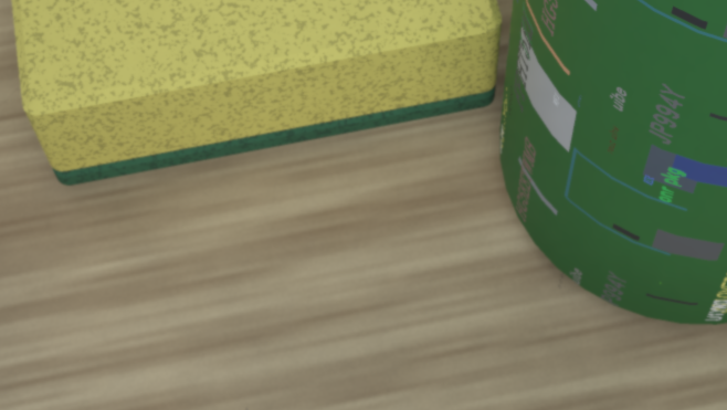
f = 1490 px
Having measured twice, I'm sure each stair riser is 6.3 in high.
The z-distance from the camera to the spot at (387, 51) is 11.9 in.
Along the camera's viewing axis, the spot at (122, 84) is 11.8 in out.
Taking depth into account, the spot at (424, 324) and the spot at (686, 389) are 2.2 in apart.
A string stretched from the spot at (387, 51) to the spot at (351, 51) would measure 0.3 in.
